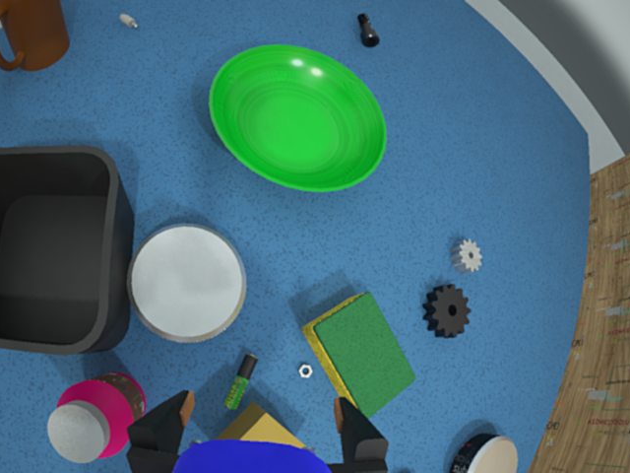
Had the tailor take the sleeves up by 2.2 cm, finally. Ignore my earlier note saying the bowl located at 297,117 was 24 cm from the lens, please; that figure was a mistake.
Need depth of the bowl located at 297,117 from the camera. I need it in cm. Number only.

33

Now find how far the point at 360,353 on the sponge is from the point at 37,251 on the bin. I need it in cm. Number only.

27

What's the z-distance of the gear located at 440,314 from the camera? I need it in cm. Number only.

30.6

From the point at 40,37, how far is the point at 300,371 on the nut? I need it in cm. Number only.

39.9

